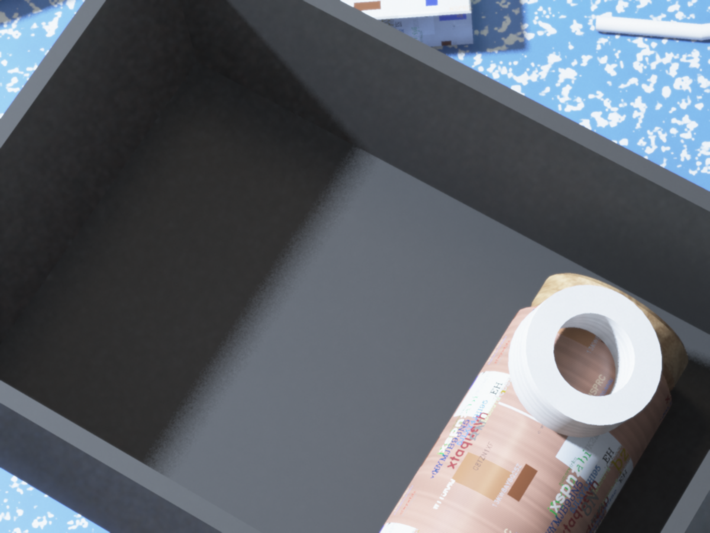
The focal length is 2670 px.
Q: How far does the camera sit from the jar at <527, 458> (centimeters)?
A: ~99.2 cm
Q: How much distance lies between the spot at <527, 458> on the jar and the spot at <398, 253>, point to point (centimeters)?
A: ~14.2 cm
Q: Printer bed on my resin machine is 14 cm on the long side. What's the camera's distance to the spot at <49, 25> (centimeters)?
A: ~115.8 cm
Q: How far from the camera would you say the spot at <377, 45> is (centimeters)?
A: ~101.4 cm
